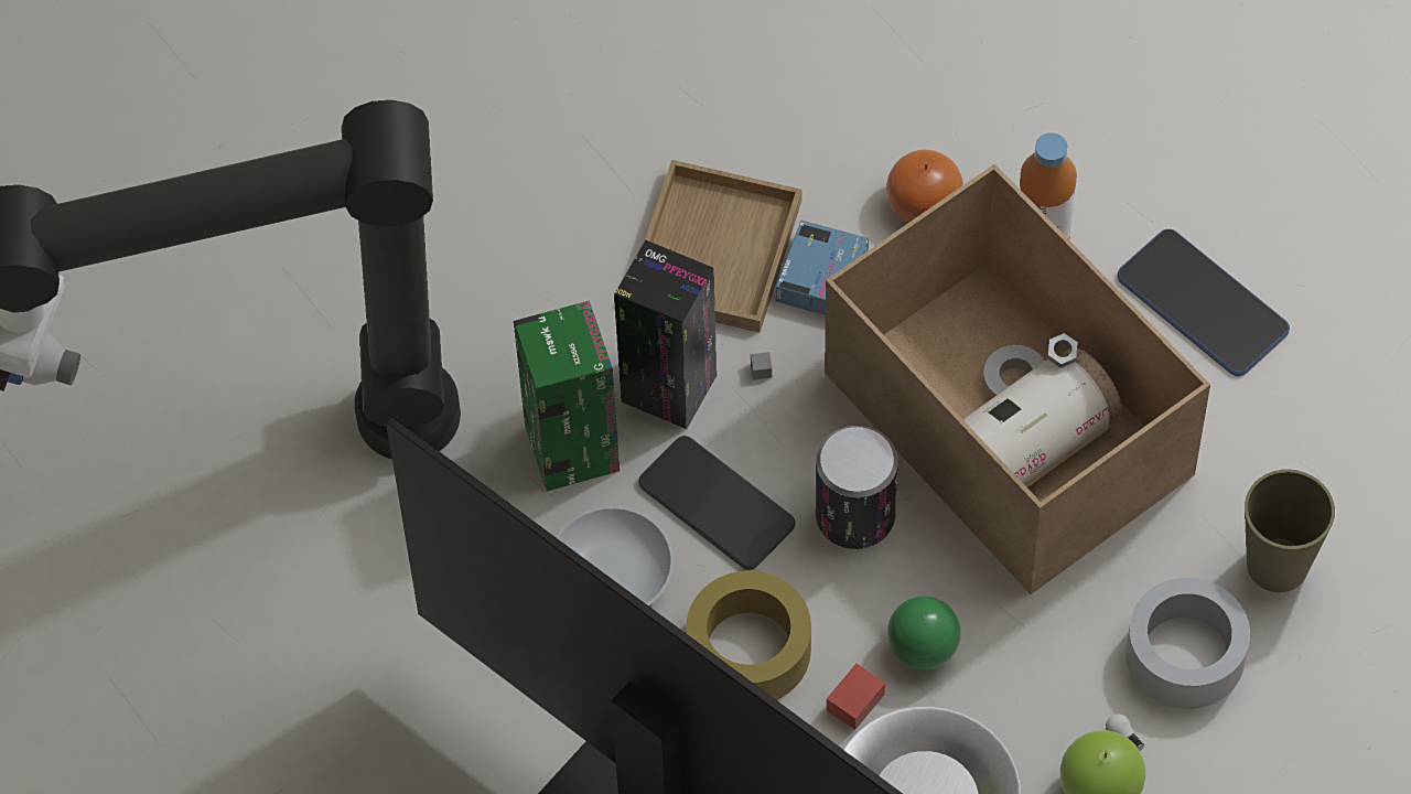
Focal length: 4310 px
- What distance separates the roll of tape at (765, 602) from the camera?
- 392 centimetres
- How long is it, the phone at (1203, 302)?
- 16 centimetres
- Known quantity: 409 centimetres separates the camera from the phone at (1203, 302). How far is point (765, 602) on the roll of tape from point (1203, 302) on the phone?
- 53 centimetres
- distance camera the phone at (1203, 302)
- 409 centimetres
